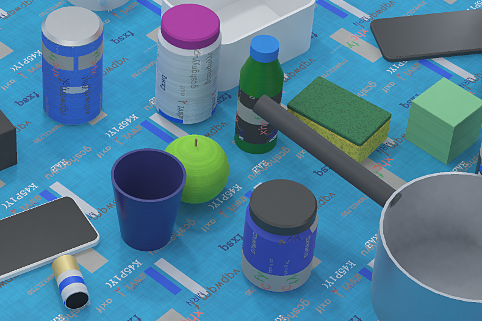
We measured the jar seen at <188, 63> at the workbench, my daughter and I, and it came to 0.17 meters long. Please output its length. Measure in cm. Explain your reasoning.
True size ≈ 17.0 cm (given)
Answer: 17.0 cm
